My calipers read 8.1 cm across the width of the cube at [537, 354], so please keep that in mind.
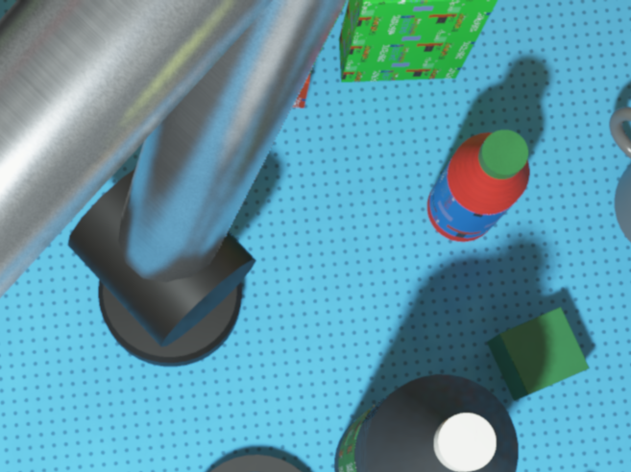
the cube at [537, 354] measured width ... 8.1 cm.
